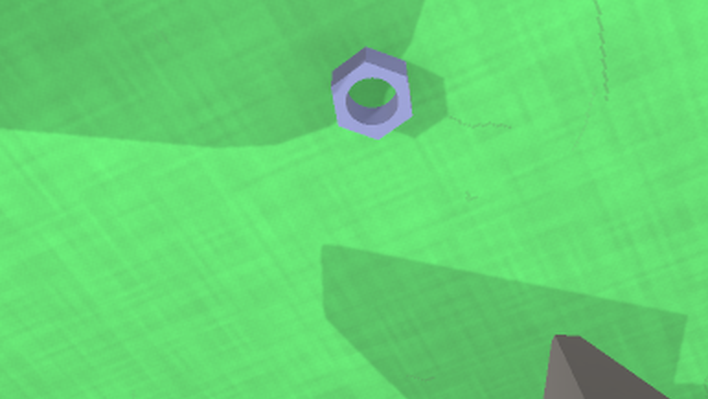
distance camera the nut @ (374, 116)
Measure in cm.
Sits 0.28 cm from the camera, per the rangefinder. About 16.2 cm, going by the photo. Is 0.28 cm a typo?
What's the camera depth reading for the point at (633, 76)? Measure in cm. Approximately 16.2 cm
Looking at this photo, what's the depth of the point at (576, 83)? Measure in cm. Approximately 16.3 cm
